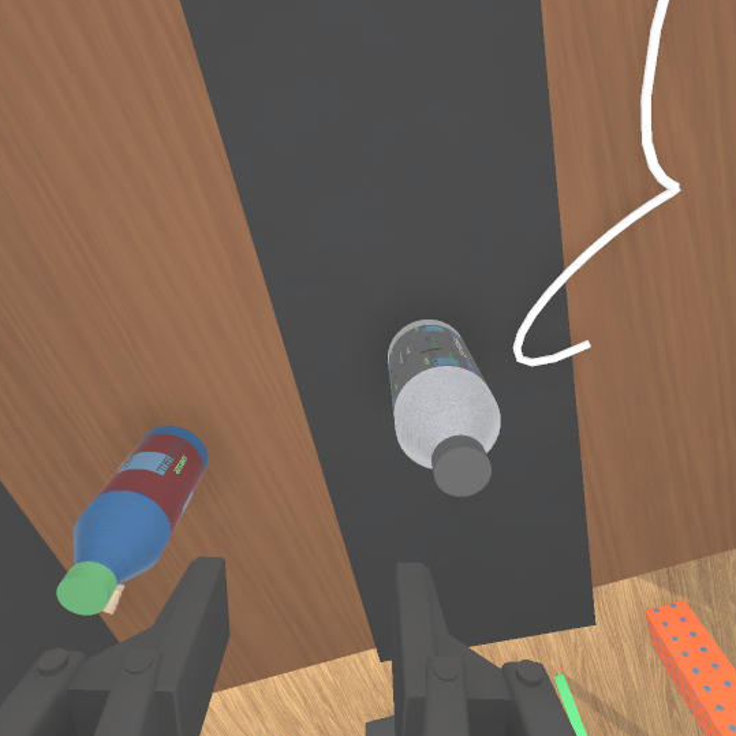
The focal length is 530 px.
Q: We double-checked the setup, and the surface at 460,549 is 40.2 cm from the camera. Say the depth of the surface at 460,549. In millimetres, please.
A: 402
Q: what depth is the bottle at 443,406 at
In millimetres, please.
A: 236
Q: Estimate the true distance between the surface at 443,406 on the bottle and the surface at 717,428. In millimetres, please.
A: 247
